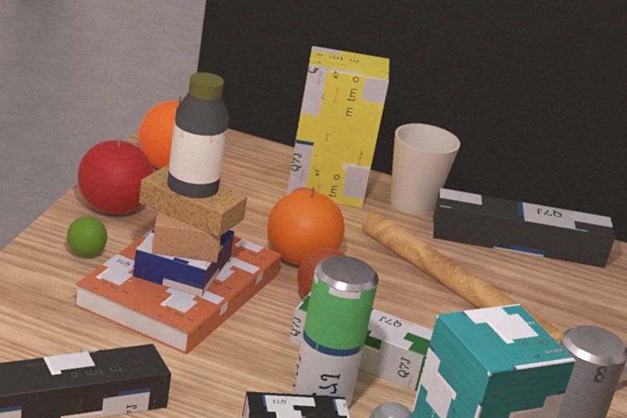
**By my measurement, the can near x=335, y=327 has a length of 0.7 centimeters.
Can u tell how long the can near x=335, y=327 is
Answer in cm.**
It looks closer to 12.1 centimeters, so I'd double-check that 0.7 centimeters.

